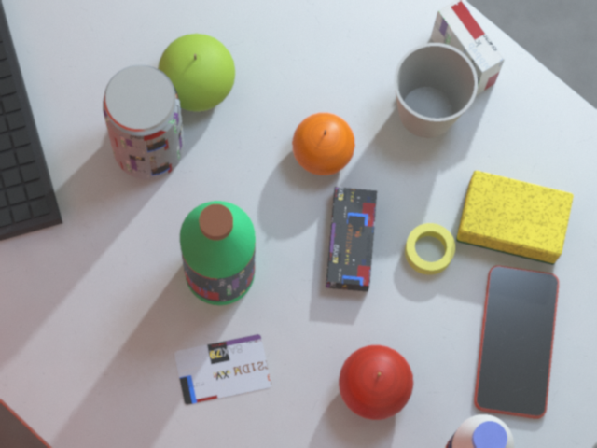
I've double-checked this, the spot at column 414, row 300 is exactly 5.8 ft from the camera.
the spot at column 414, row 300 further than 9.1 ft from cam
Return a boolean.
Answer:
false
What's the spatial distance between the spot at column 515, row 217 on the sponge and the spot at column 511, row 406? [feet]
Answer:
0.7
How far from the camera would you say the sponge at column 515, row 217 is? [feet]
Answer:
5.8
